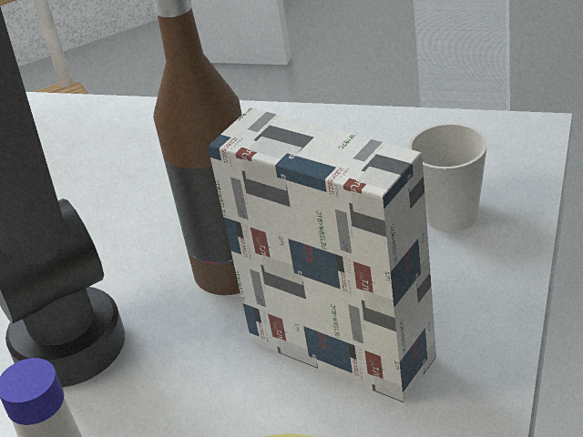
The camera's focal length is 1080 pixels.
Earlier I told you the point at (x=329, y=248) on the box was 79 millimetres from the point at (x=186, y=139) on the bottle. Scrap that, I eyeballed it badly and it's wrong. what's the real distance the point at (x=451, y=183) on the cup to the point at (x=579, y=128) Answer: 1817 millimetres.
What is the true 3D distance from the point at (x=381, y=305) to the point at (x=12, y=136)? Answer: 305 millimetres.
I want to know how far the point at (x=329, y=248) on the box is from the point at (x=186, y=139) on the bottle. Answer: 171 millimetres.
